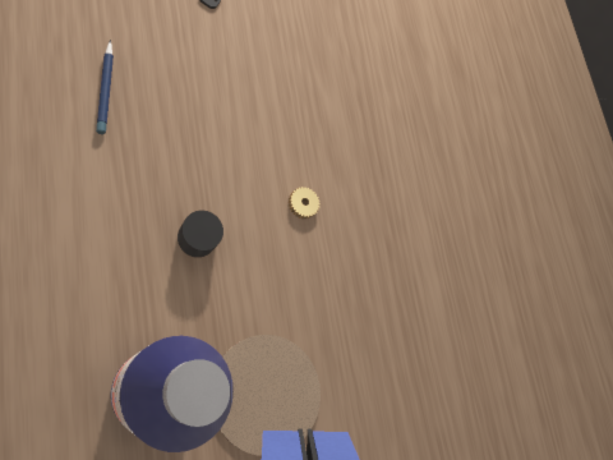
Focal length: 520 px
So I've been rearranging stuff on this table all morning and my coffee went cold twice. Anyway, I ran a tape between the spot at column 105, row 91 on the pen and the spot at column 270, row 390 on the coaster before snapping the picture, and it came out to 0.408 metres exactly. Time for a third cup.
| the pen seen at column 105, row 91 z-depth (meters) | 0.619 |
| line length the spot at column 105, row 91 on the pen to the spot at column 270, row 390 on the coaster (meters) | 0.408 |
